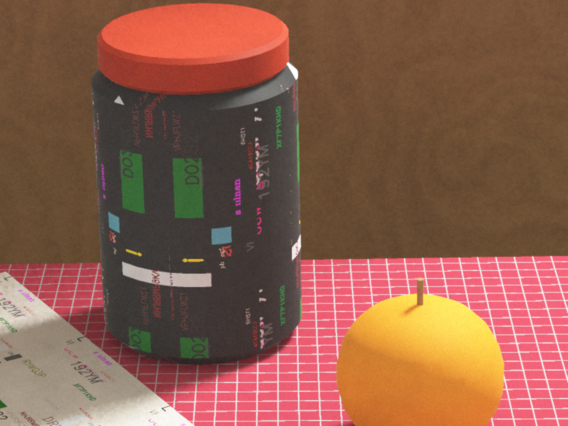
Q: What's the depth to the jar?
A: 81.8 centimetres.
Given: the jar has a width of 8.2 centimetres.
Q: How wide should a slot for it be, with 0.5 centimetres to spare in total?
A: 8.7 centimetres.
